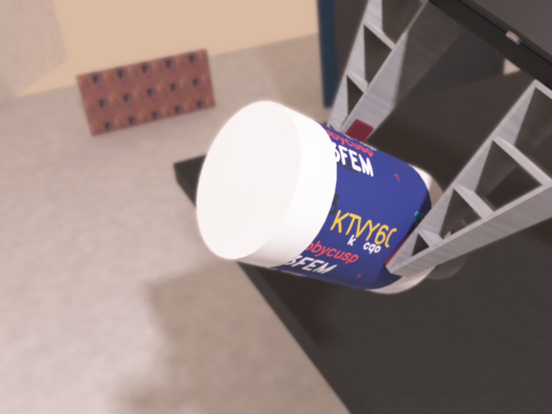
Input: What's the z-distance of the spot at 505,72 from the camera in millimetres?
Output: It's about 3528 millimeters away.
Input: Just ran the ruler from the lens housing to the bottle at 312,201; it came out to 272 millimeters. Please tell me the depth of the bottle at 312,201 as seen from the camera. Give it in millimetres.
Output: The camera is 272 millimeters from the bottle at 312,201.
